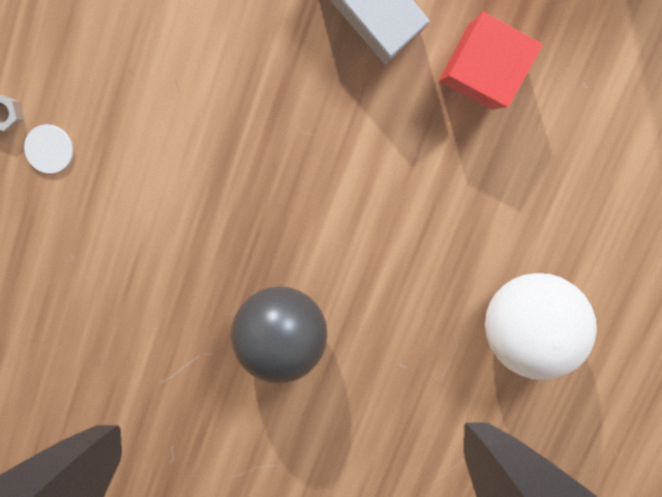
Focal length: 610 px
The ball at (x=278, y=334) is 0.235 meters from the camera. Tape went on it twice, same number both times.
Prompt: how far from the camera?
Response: 0.235 meters

